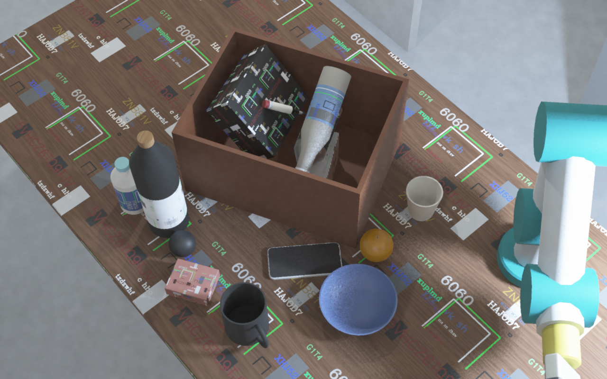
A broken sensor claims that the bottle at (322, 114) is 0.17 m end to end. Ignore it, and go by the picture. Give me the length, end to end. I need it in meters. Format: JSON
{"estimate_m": 0.22}
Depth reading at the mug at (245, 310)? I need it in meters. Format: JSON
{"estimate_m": 1.8}
